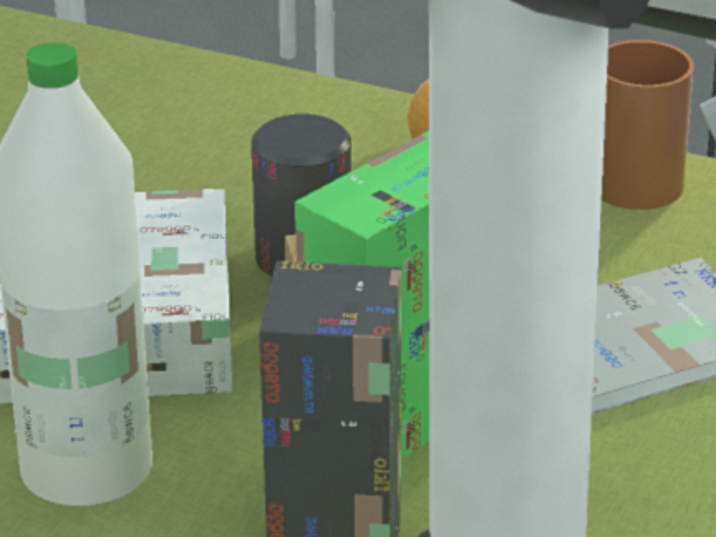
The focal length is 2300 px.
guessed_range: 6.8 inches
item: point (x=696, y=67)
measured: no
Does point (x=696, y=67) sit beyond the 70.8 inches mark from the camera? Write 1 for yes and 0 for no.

1

